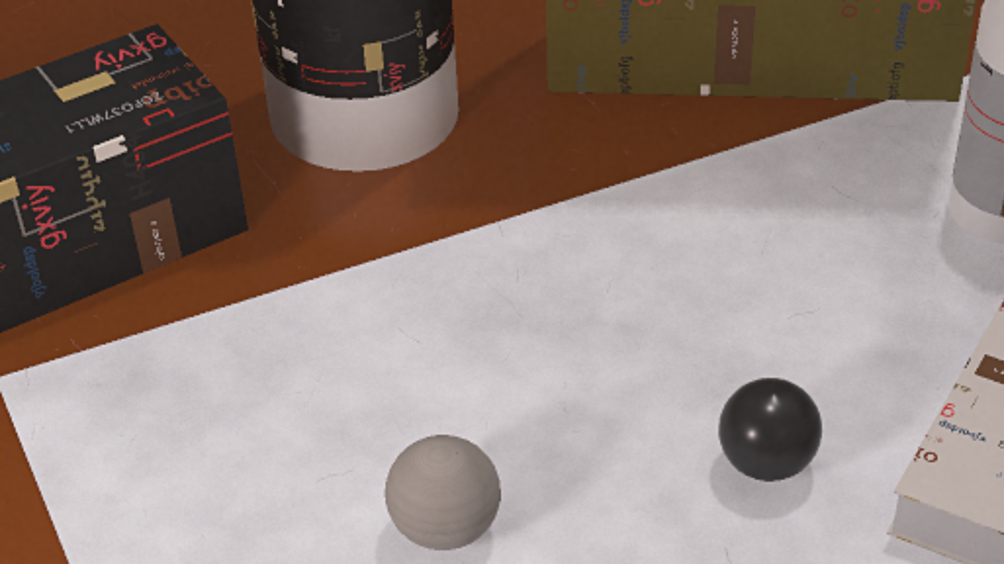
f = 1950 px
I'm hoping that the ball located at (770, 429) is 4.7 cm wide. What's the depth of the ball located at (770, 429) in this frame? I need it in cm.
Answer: 72.7 cm
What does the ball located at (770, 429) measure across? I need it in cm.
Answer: 3.8 cm
